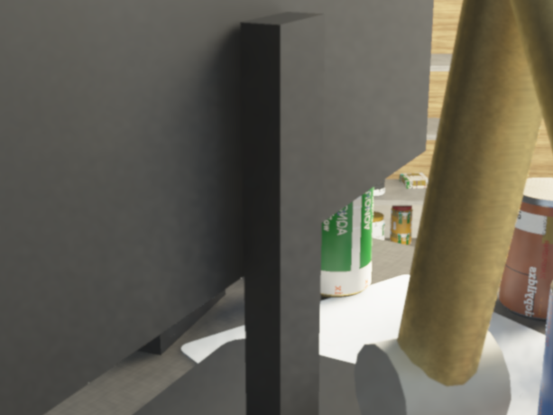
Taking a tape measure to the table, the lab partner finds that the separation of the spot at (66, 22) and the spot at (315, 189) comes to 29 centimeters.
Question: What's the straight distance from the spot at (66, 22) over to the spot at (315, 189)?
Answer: 29 centimeters

